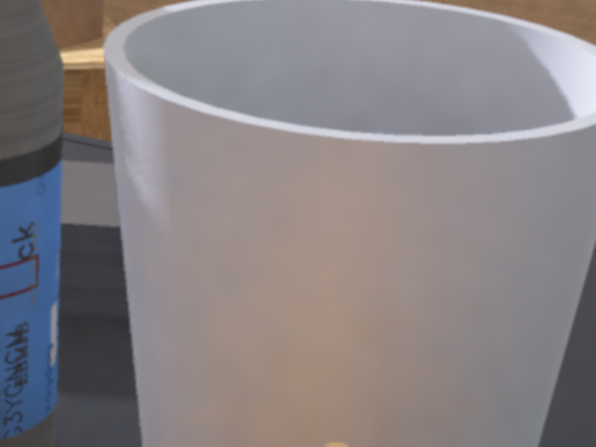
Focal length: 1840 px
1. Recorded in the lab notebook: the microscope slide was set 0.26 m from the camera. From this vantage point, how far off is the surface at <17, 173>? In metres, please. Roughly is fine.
0.32 m
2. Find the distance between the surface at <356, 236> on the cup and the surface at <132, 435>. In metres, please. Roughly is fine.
0.13 m
